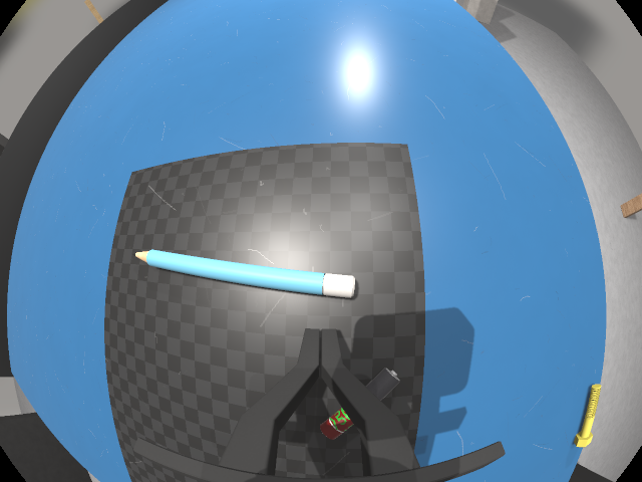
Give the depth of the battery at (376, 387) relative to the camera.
9 cm
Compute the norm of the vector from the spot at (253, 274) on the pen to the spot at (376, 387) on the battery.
7.8 cm
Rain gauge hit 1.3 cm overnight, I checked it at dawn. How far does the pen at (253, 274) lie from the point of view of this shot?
10.8 cm
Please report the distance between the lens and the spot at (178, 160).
14.8 cm
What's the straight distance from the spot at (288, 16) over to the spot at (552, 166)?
33.3 cm
